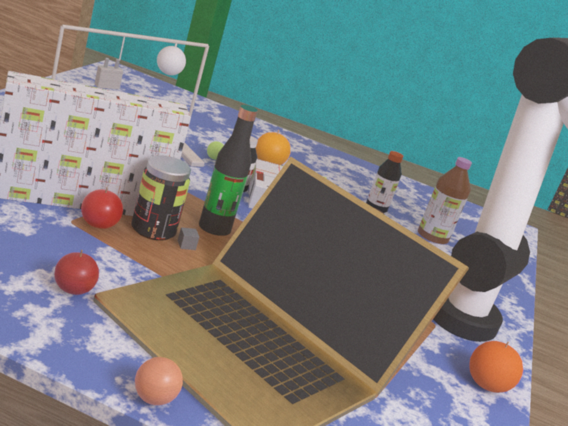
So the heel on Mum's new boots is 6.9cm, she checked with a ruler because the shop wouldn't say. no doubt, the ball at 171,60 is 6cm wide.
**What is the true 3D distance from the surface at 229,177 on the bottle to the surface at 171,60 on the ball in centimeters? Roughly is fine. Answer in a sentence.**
The distance from the surface at 229,177 on the bottle to the surface at 171,60 on the ball is 37cm.

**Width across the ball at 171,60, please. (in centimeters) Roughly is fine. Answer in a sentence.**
The physical width of the ball at 171,60 comes out to 6cm.

